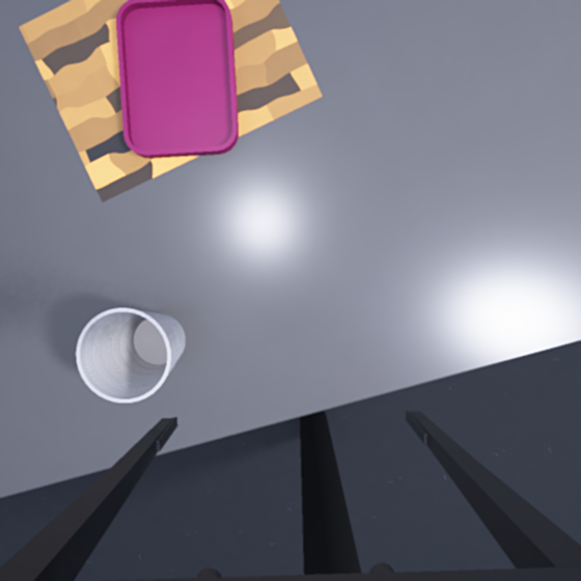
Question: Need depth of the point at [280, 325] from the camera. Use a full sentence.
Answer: The camera is separated from the point at [280, 325] by 14 inches.

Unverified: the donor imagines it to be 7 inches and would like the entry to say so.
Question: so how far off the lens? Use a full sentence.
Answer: Measured from the camera, the point at [280, 325] is 14 inches away.

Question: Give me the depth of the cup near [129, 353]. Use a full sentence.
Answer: The camera sees the cup near [129, 353] at a depth of 14 inches.

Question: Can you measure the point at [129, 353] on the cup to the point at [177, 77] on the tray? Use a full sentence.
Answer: The straight-line distance between the point at [129, 353] on the cup and the point at [177, 77] on the tray is 12 inches.

